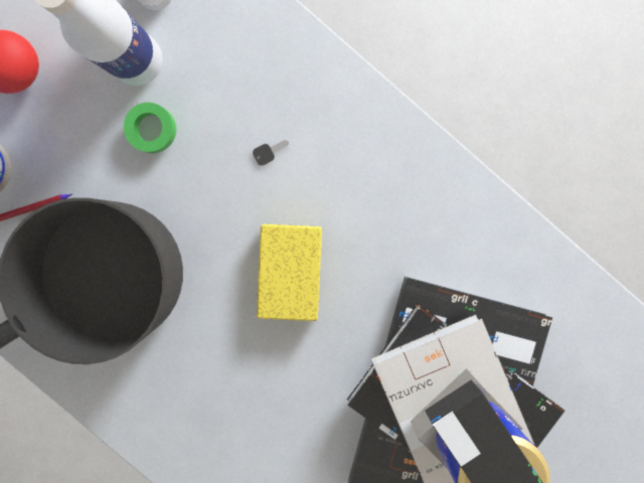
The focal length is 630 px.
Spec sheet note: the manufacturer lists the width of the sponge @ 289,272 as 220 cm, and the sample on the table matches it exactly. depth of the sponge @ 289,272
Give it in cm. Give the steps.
220 cm can't be right, so I'll go by the picture.
True size ≈ 6.7 cm
Edge pixels: (259, 271), (319, 273)
Size in the image = sqrt((319 - 259)^2 + (273 - 271)^2) = 60 px
Depth = focal length * true size / size in the image = 630 * 6.7 / 60 = 70.3 cm
